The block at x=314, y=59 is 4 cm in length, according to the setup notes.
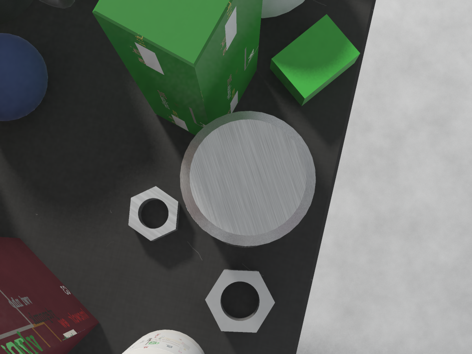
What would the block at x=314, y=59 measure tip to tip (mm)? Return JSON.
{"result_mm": 40}
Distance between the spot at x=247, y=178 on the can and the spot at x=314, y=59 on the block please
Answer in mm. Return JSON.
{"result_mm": 132}
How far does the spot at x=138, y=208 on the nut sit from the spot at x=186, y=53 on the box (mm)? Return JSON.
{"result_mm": 173}
